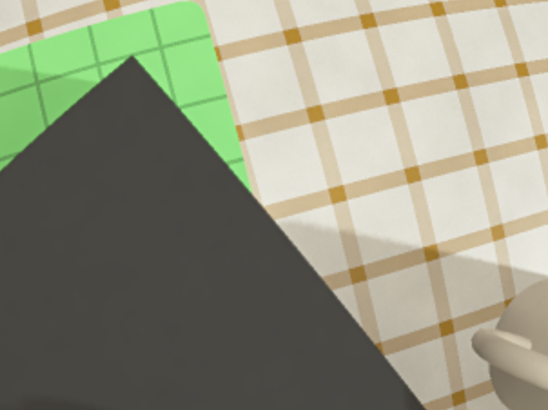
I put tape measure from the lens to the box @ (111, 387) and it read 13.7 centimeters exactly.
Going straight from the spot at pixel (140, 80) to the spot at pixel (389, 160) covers 9.4 centimeters.
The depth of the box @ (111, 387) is 13.7 centimeters.
